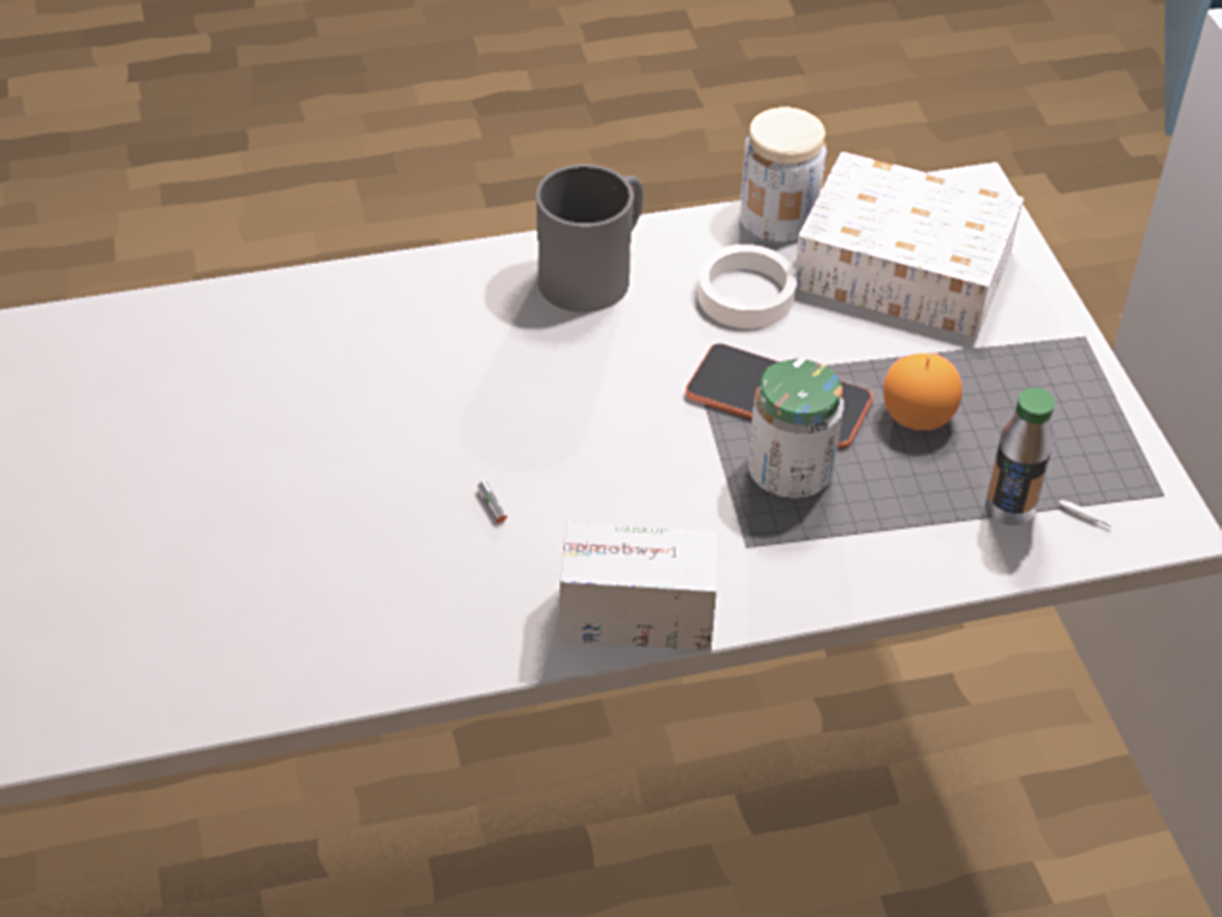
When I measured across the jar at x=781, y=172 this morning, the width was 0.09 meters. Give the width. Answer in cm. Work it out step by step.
Physical size: about 9.0 cm (from the question)
So the width is 9.0 cm.
